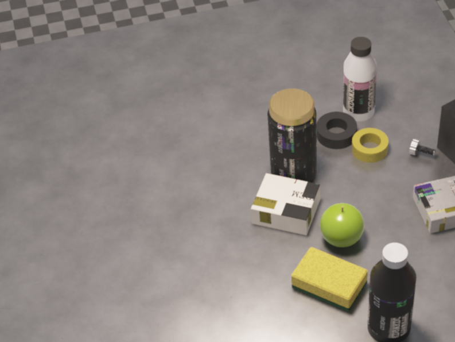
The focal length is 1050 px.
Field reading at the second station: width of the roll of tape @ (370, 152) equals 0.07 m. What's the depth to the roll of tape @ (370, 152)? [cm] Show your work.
True size = 7.0 cm, as given
Edge pixels: (352, 145), (388, 145)
Apparent size = 388 − 352 = 36 px
Distance from the camera = focal length × true size / apparent size = 1050 × 7.0 / 36 = 204.2 cm
